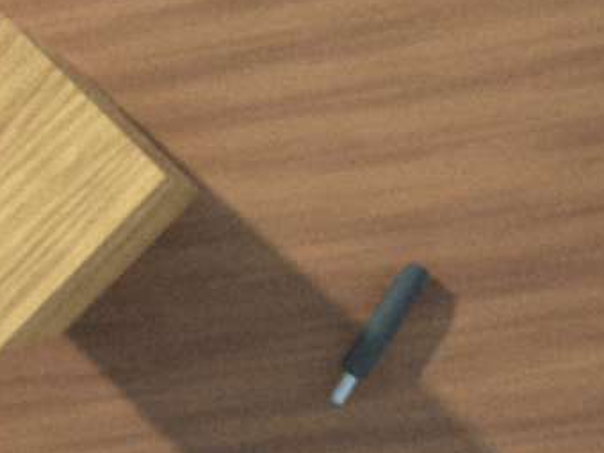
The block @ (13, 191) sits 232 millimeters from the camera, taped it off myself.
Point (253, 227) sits 302 millimeters from the camera.
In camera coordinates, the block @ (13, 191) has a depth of 232 millimeters.
